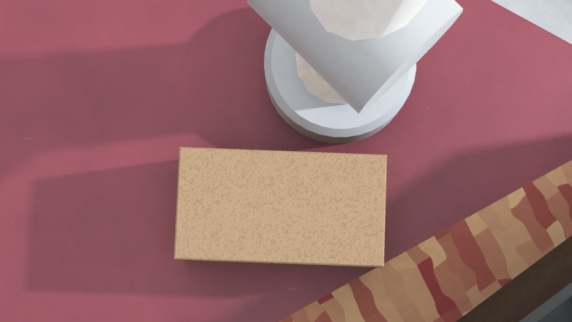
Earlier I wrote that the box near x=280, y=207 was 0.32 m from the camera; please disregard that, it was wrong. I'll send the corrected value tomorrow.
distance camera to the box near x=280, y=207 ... 0.52 m
